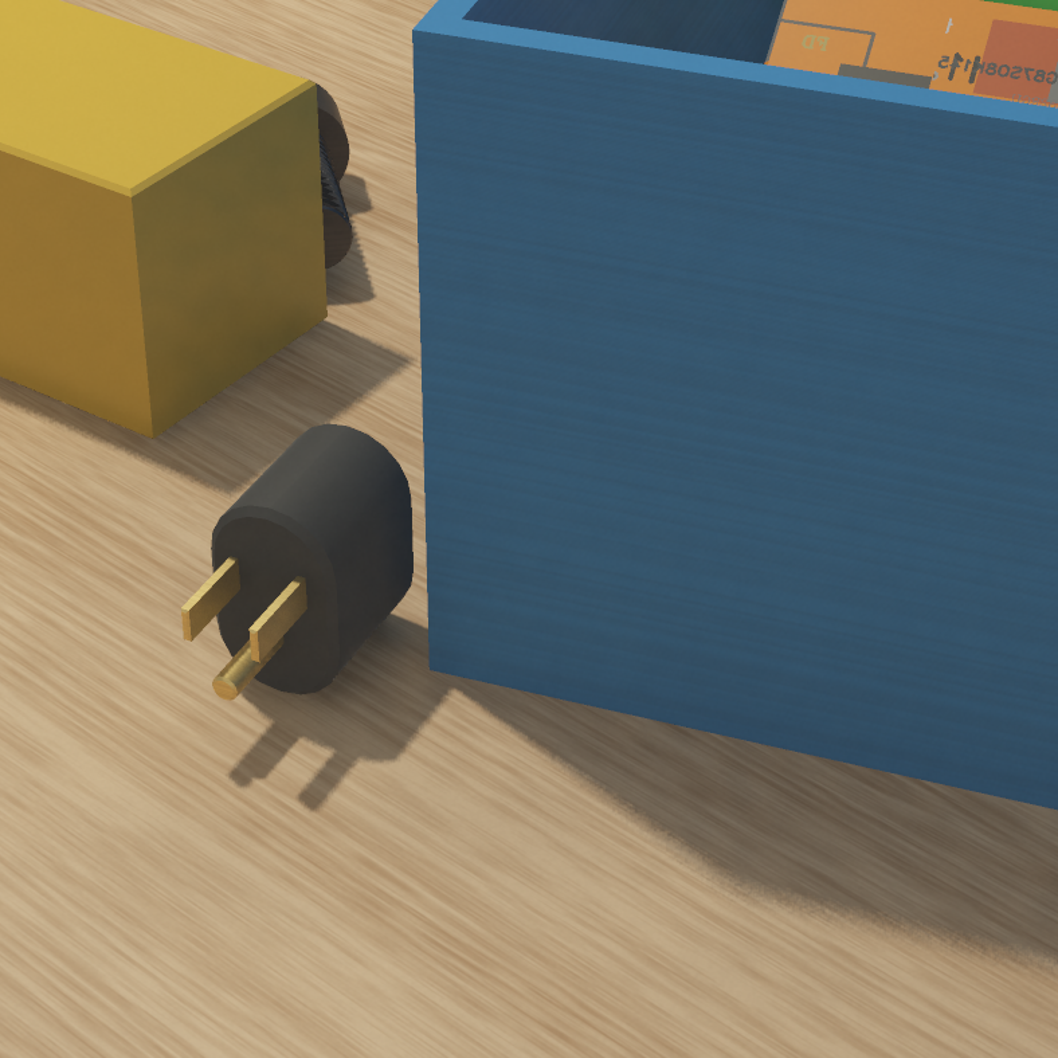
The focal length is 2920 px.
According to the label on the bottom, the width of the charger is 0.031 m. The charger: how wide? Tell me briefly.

0.031 m, going by the figure you gave.

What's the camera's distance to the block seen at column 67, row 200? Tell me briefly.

Depth: 0.39 m.

